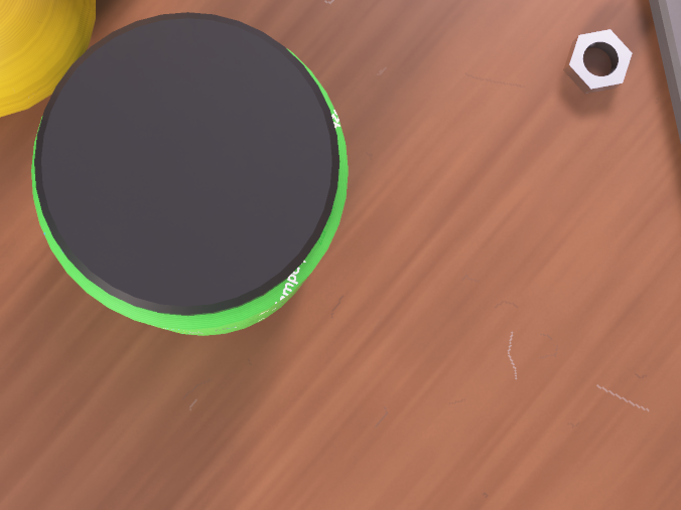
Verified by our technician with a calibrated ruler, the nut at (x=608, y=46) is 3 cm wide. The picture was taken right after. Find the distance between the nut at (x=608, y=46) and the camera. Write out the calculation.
Physical span = 3.0 cm (from the question)
Endpoints: (575, 82), (620, 41)
Apparent span = √((620 - 575)² + (82 - 41)²) = 61 px
Focal length ≈ 1490 px
Depth = focal length × physical span / apparent span = 1490 × 3.0 / 61 = 73.3 cm
